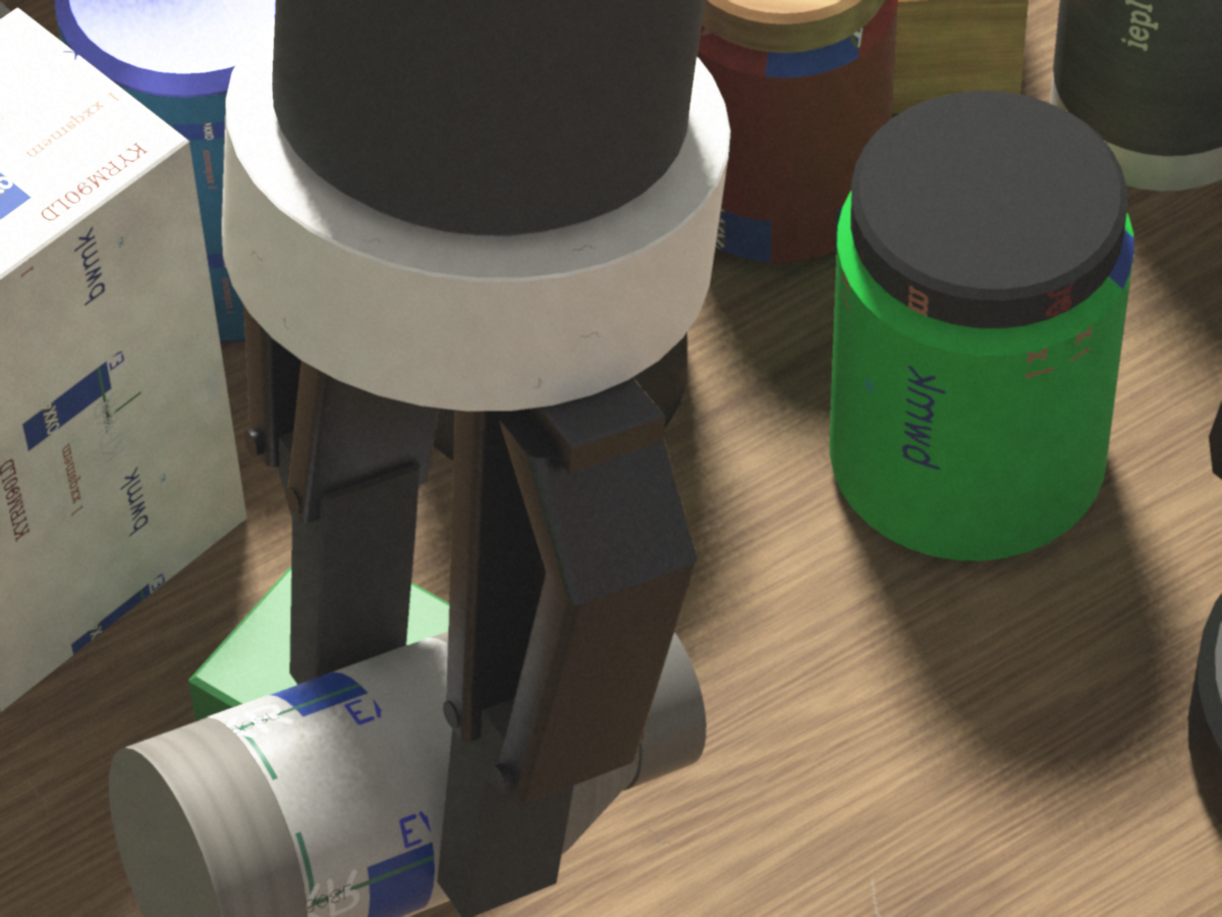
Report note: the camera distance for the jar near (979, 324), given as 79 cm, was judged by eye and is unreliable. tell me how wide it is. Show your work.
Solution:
Distance ≈ 103.5 cm
Edges: (834, 319), (1124, 331)
Apparent size = √((1124 − 834)² + (331 − 319)²) = 290 px
Focal length ≈ 4070 px
Physical size = distance × apparent size ÷ focal length = 103.5 × 290 ÷ 4070 = 7.4 cm
